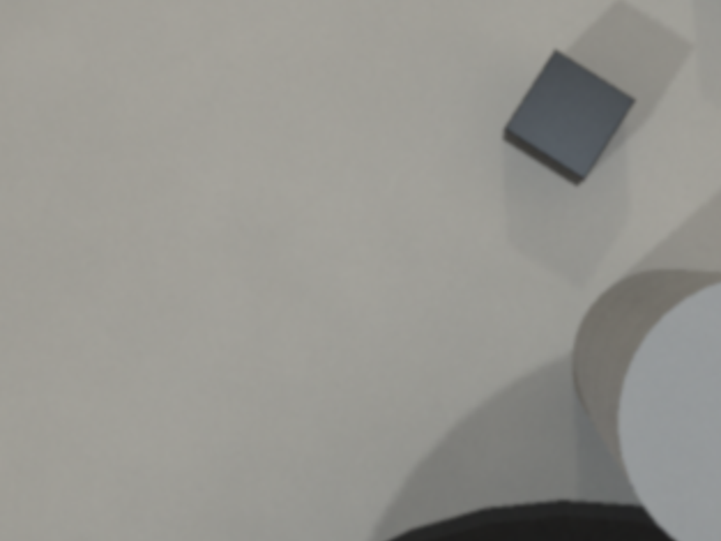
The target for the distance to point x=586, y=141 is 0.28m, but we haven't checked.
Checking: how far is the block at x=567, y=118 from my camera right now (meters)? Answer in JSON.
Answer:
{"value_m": 0.217}
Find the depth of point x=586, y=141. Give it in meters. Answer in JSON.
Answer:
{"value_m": 0.216}
